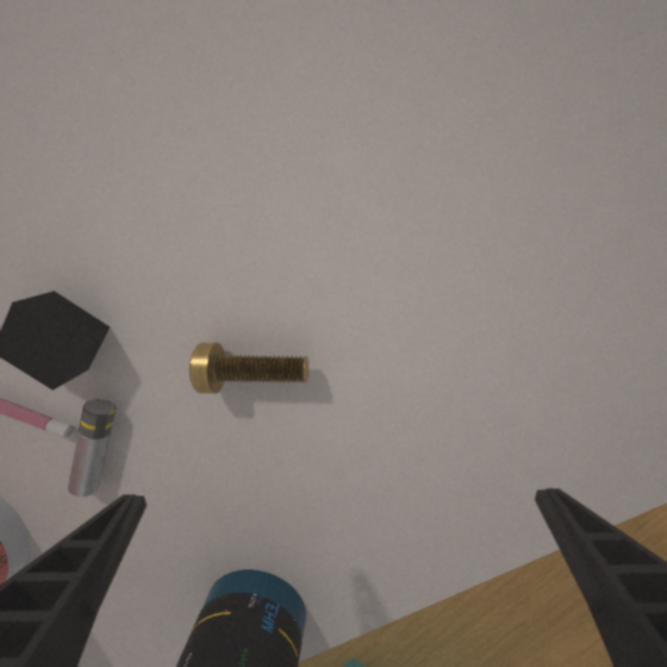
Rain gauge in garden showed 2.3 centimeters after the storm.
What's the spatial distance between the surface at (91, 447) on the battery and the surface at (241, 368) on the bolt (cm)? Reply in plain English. Straight-line distance, the surface at (91, 447) on the battery to the surface at (241, 368) on the bolt: 9 centimeters.
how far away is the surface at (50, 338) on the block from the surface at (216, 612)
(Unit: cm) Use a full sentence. The Euclidean distance from the surface at (50, 338) on the block to the surface at (216, 612) measures 15.4 centimeters.
